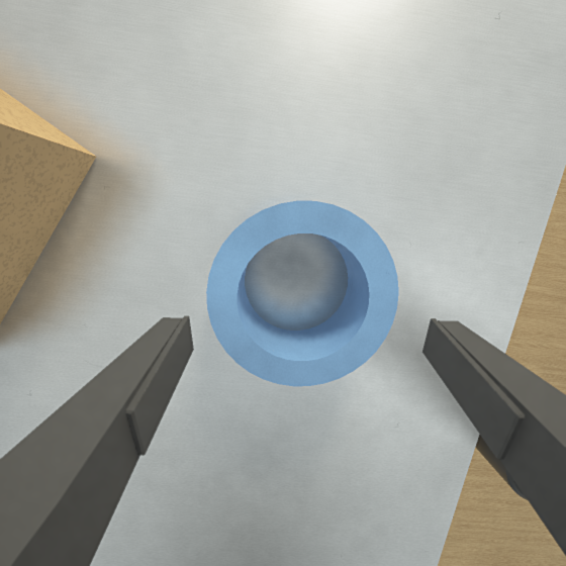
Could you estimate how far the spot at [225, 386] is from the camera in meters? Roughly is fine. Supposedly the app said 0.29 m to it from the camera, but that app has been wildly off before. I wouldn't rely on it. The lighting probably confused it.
0.23 m
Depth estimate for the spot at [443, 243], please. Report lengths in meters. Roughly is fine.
0.21 m
